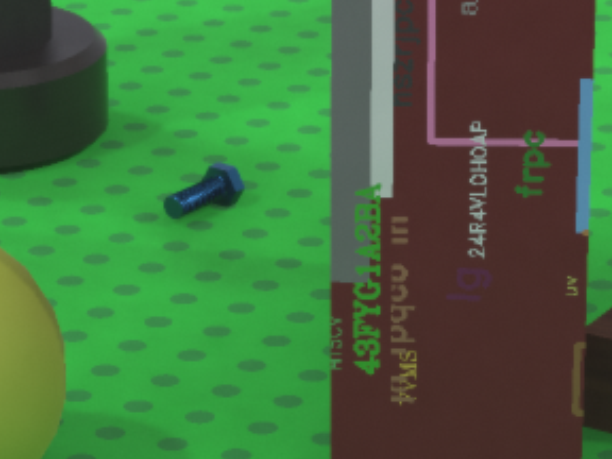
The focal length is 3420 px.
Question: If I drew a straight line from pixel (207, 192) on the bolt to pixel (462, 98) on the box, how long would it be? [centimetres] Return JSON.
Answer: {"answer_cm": 25.5}

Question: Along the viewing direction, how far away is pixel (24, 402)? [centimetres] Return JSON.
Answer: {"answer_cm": 85.3}

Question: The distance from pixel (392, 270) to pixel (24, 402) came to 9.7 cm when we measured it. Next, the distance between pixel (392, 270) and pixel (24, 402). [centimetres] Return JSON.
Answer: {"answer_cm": 9.7}

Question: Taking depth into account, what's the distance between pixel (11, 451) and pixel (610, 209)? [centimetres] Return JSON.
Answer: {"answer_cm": 29.4}

